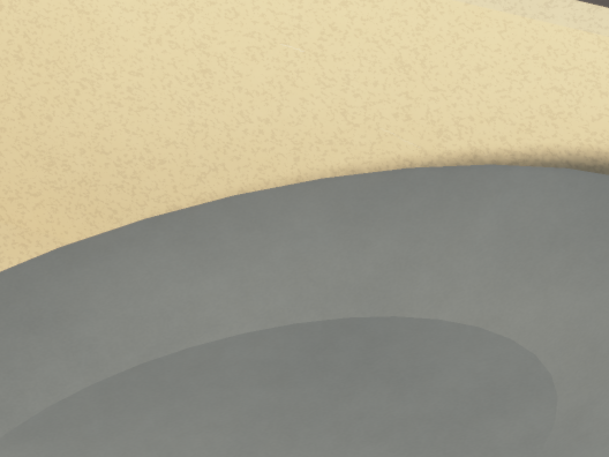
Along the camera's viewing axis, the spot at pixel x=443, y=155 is 144 cm out.
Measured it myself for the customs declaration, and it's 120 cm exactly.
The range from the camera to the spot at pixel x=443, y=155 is 120 cm.
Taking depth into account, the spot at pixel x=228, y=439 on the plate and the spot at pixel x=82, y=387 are 5 cm apart.
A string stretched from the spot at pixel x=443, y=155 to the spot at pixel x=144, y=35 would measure 7 cm.
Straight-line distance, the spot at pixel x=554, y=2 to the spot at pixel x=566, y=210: 6 cm.
